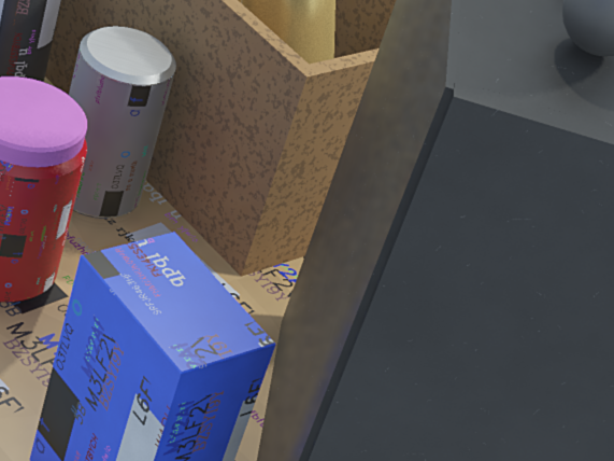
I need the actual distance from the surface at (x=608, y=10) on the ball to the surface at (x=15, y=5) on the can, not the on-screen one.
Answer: about 569 millimetres
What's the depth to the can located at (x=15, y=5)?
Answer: about 1205 millimetres
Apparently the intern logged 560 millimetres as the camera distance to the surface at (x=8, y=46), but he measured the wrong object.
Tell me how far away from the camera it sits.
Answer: about 1225 millimetres
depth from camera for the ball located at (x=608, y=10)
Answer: about 747 millimetres
